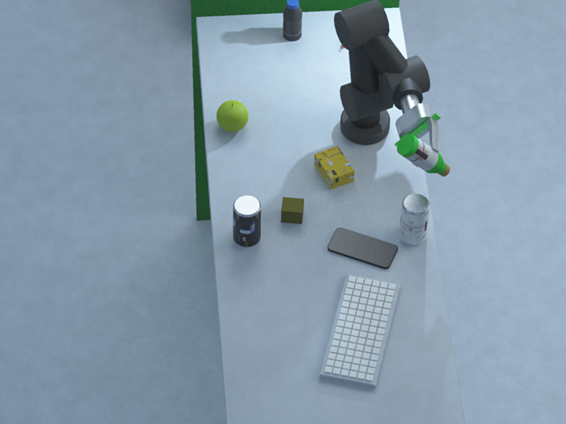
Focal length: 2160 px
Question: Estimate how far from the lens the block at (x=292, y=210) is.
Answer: roughly 515 cm

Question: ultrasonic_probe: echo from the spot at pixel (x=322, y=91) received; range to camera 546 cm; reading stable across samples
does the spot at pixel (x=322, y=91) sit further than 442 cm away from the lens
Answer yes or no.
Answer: yes

